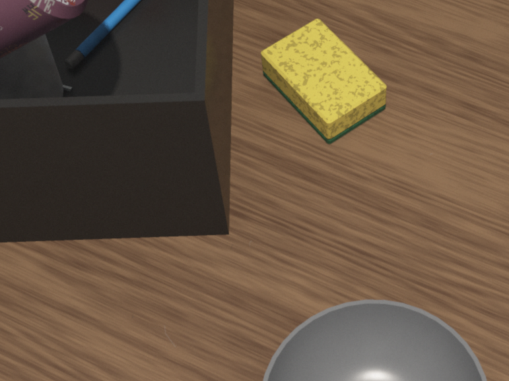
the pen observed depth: 981 mm
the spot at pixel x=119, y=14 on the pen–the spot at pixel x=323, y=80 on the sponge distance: 198 mm
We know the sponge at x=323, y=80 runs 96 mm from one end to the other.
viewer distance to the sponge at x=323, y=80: 913 mm
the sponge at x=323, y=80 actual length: 96 mm
